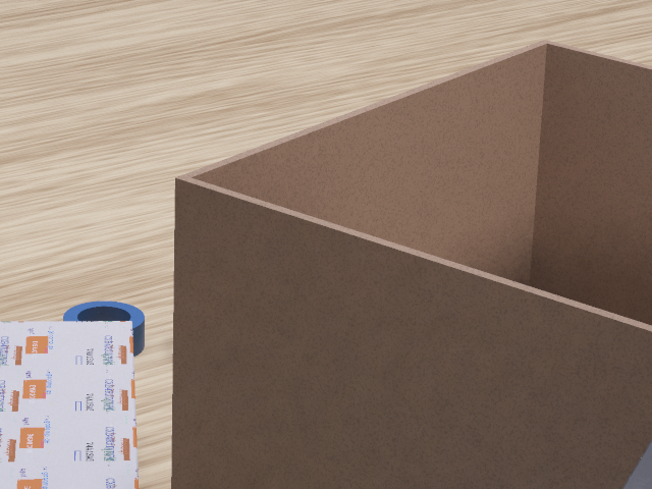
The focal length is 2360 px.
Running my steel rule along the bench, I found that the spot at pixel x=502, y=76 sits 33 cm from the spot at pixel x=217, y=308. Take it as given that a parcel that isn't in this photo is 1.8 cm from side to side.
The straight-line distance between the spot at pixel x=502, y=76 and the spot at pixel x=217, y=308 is 33 cm.
